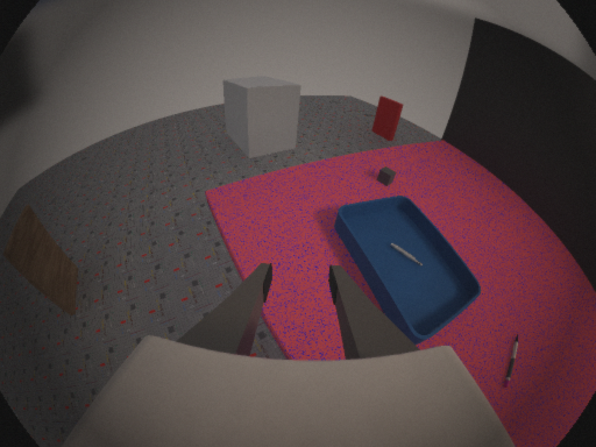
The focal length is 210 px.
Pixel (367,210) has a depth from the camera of 31 centimetres.
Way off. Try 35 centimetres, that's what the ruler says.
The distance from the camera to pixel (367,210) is 35 centimetres.
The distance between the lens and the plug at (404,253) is 29 centimetres.
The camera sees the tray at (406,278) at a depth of 27 centimetres.
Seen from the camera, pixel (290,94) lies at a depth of 200 centimetres.
